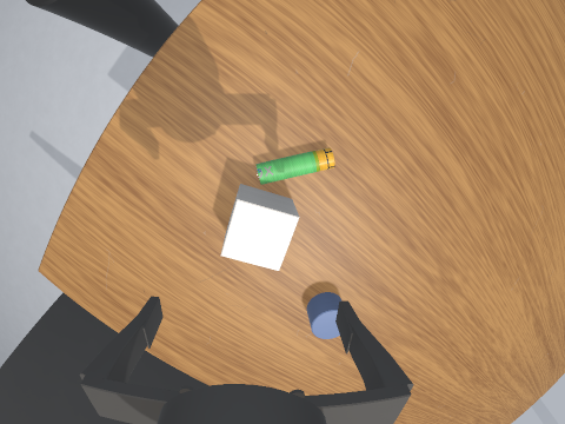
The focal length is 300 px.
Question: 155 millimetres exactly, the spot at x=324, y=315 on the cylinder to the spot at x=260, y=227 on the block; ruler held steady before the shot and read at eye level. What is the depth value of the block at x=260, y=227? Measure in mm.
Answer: Depth: 290 mm.

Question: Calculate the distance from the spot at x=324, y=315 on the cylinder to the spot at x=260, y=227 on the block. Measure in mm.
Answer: According to the information above, 155 mm.

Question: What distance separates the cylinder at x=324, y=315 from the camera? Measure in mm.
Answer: The depth is 360 mm.

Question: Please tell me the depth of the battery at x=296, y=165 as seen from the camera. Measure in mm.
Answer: 313 mm from the camera.

